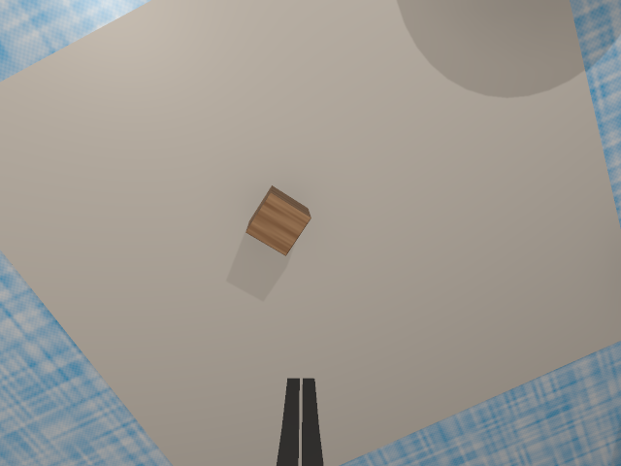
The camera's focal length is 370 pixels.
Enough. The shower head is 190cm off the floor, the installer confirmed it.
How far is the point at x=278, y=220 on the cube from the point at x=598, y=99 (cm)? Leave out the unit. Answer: 20.6
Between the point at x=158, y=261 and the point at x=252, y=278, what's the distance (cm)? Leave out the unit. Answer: 5.9
